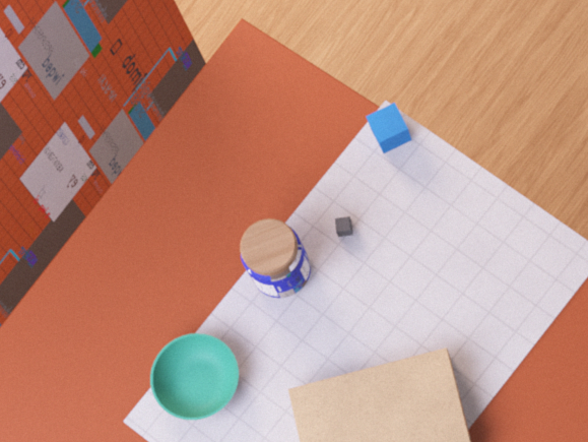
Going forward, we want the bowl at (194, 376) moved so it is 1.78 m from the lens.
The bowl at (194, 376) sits 2.83 m from the camera.
